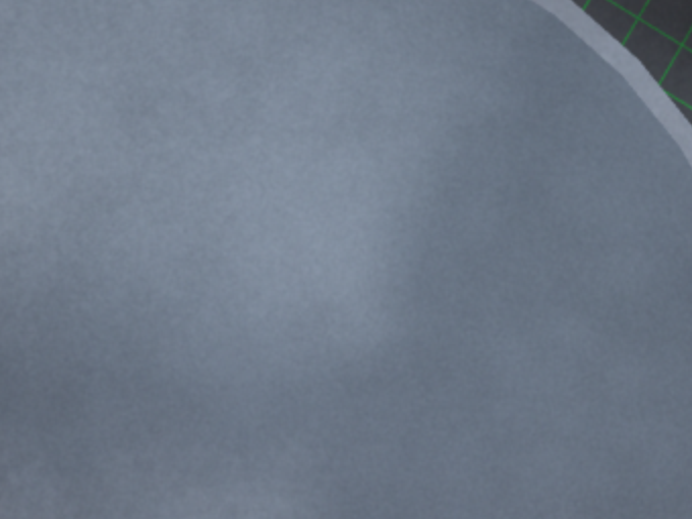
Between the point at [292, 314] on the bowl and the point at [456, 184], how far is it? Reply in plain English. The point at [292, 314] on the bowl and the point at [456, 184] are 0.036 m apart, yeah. The segment joining the point at [292, 314] on the bowl and the point at [456, 184] has a length of 0.036 m.
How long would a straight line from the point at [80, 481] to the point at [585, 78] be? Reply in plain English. As the crow flies, the point at [80, 481] to the point at [585, 78] is 0.103 m.
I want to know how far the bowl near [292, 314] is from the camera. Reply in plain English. Measured from the camera, the bowl near [292, 314] is 0.165 m away.
